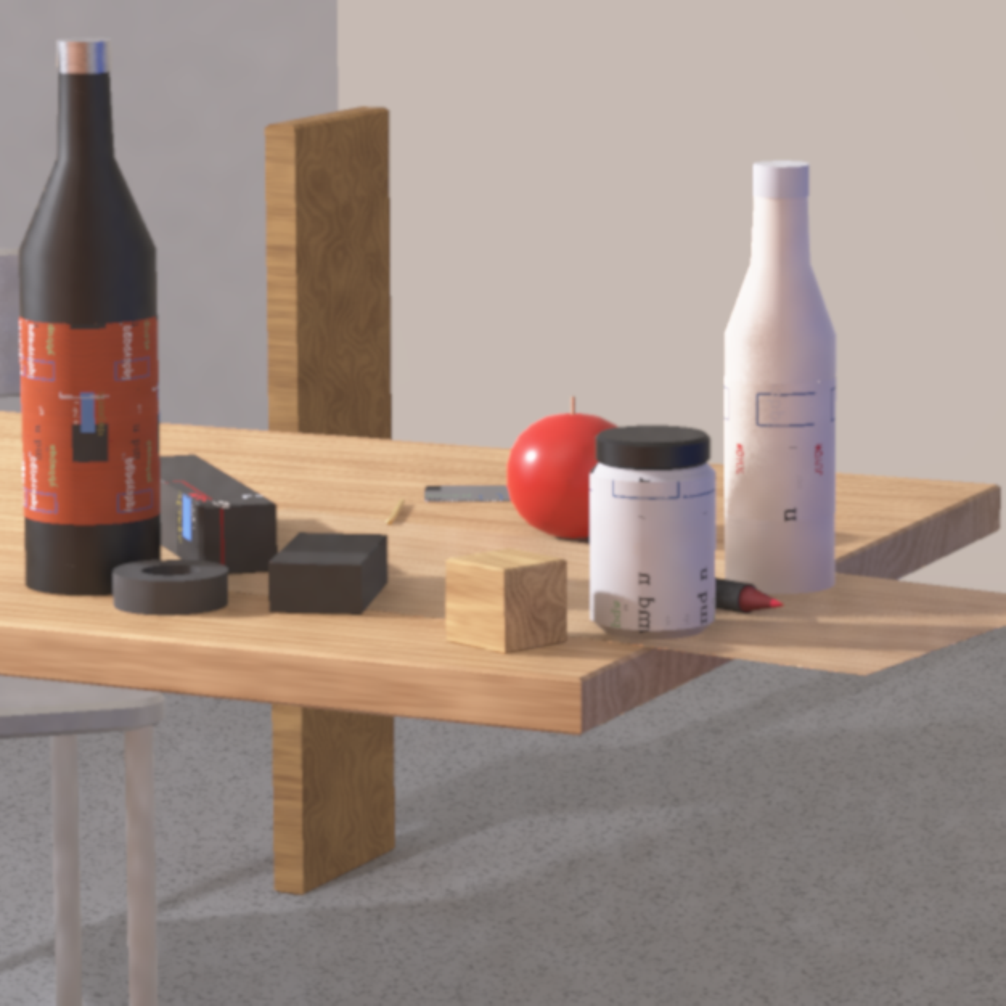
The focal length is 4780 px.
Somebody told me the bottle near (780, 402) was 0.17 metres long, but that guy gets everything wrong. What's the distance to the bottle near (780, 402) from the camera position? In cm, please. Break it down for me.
True size ≈ 23.4 cm
Edge pixels: (780, 161), (780, 593)
Size in the image = 593 − 161 = 432 px
Depth = focal length × true size ÷ size in the image = 4780 × 23.4 ÷ 432 = 258.9 cm
